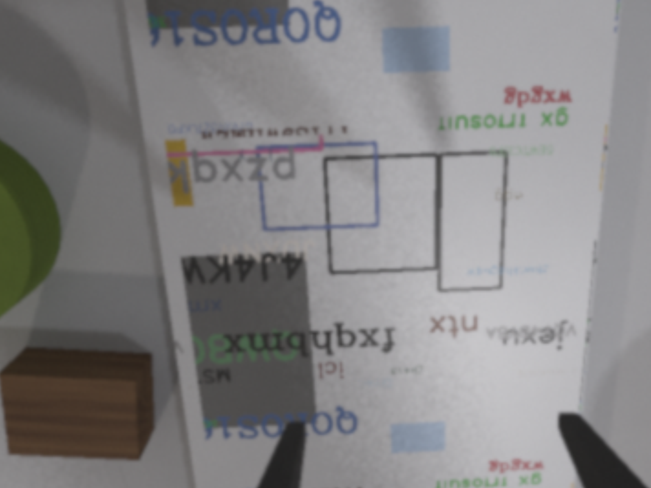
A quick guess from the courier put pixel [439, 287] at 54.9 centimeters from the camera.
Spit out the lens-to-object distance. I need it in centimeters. 17.7
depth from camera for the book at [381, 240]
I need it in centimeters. 17.3
